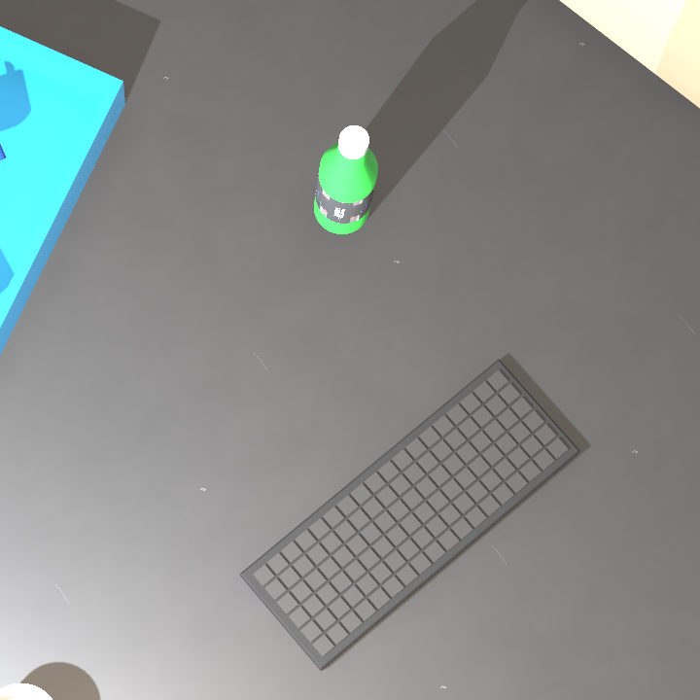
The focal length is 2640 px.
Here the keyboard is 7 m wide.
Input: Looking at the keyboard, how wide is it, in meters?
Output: That 7 m doesn't fit this picture. I'd estimate 0.13 m.
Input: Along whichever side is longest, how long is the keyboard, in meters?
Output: Around 0.36 m, longest side.
